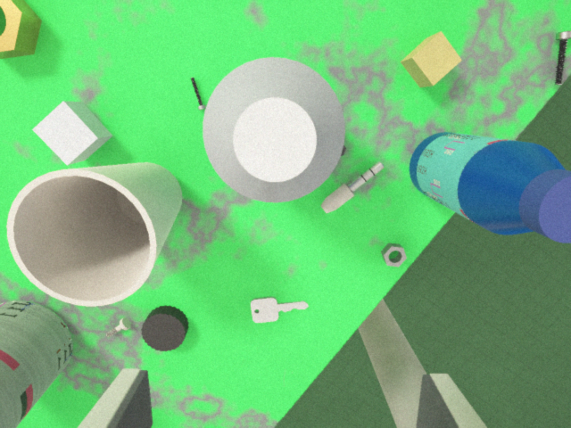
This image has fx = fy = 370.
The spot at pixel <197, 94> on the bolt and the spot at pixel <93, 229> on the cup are 11.2 cm apart.
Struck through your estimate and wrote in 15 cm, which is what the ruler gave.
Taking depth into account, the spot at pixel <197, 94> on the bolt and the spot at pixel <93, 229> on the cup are 15 cm apart.
